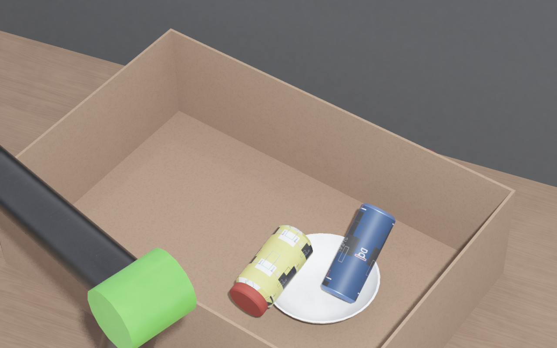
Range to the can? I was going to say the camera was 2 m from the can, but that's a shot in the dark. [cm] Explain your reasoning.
True size ≈ 13.4 cm
Edges: (337, 295), (380, 208)
Size in the image = √((380 - 337)² + (295 - 208)²) = 97 px
Focal length ≈ 1340 px
Distance from the camera = focal length · true size / size in the image = 1340 · 13.4 / 97 = 185.1 cm
